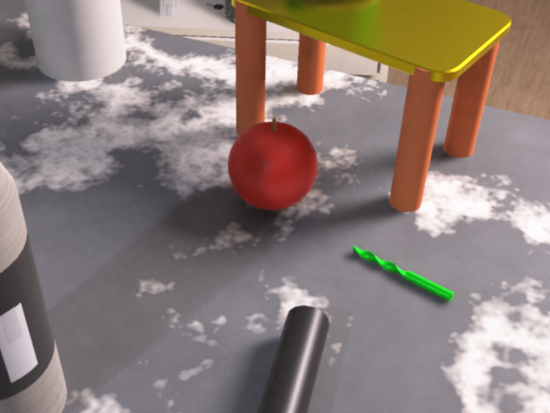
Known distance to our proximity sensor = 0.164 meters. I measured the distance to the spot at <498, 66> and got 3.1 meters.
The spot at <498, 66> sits 3.1 meters from the camera.
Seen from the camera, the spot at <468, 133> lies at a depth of 0.698 meters.
